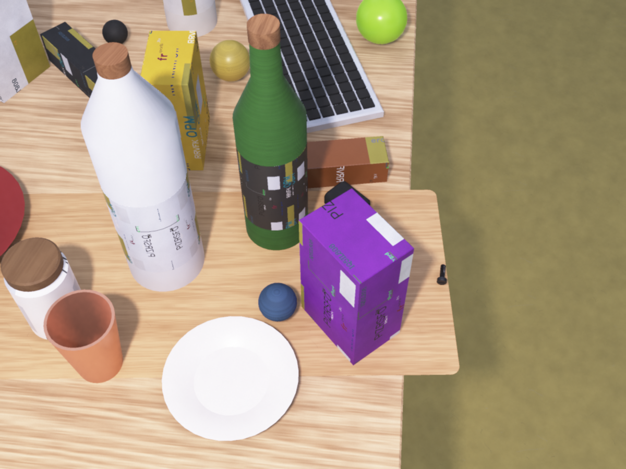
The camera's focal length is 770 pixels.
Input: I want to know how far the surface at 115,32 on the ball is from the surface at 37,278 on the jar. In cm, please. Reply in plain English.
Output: Roughly 48.6 cm in a straight line.
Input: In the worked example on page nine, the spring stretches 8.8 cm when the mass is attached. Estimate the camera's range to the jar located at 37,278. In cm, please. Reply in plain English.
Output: The depth is 76.2 cm.
